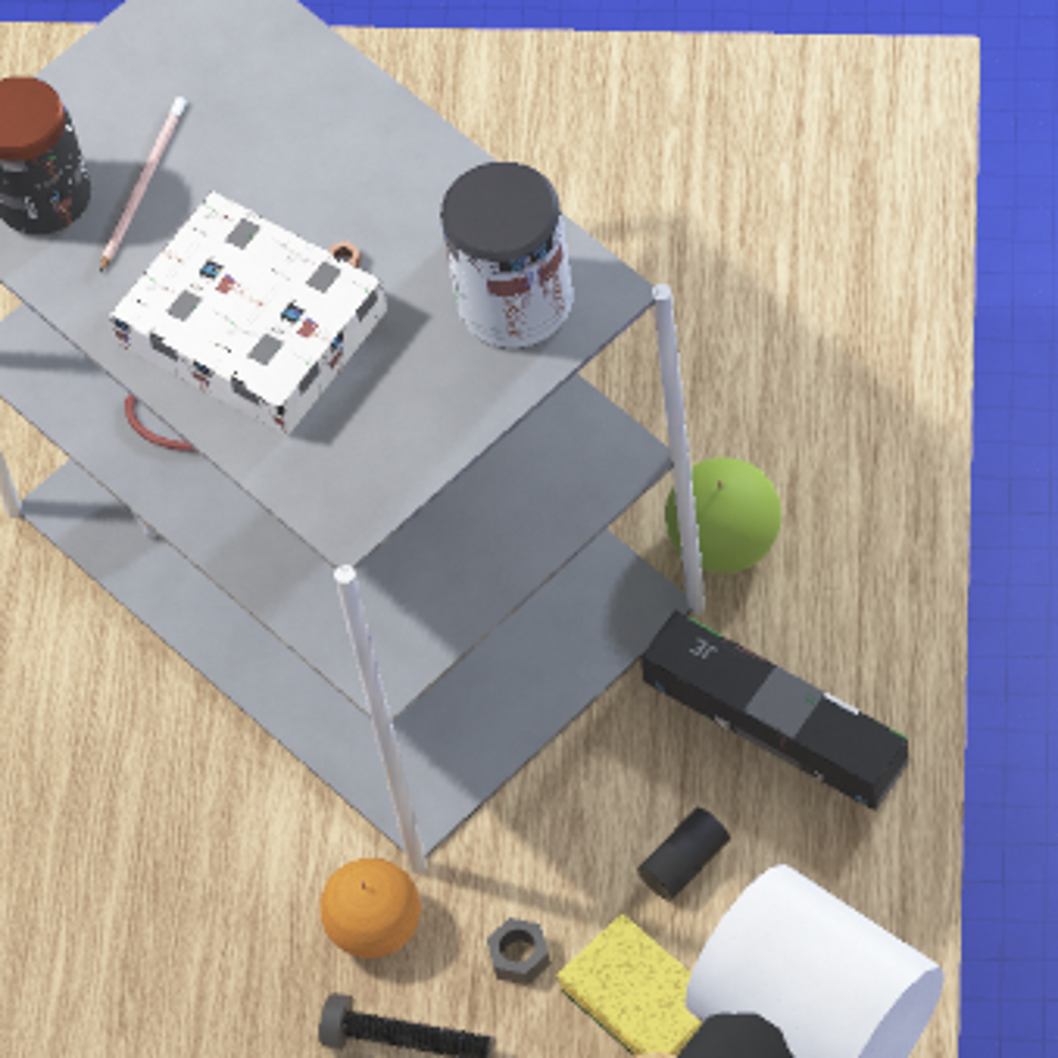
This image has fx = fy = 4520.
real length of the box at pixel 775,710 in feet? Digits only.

0.7

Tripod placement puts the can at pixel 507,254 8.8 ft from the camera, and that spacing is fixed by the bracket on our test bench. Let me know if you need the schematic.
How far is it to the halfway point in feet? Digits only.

4.4

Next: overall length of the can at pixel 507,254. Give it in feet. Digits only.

0.4

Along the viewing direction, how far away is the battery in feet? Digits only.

9.9

